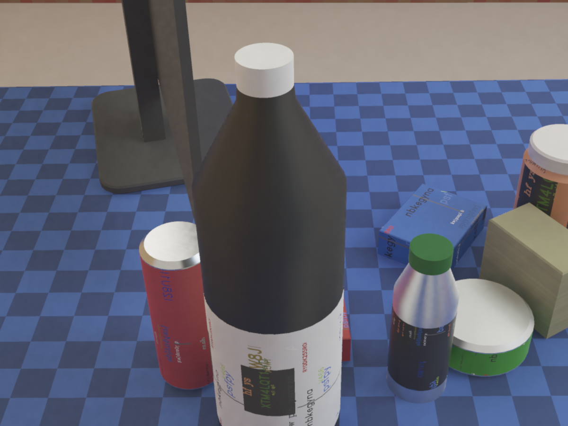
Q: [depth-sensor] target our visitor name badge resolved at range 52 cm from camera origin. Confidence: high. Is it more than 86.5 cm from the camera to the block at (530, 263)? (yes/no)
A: No
